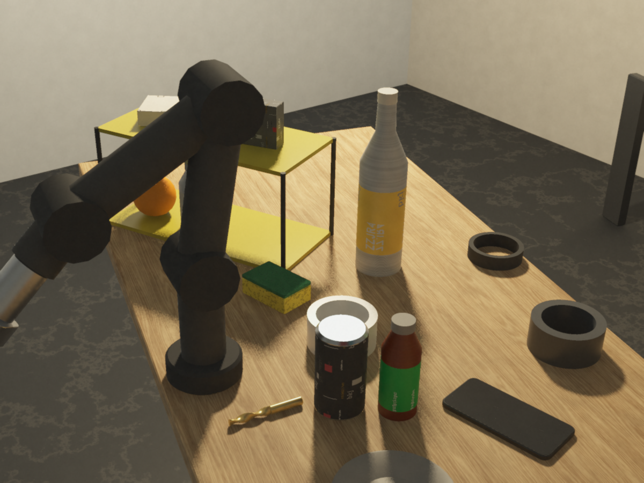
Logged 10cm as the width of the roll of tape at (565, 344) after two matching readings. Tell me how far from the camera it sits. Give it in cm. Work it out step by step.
True span: about 10.0 cm (your figure)
Edges: (528, 326), (603, 341)
Apparent span = sqrt((603 - 528)^2 + (341 - 326)^2) = 76 px
Focal length: about 900 px
Depth = focal length * true span / apparent span = 900 * 10.0 / 76 = 118.4 cm
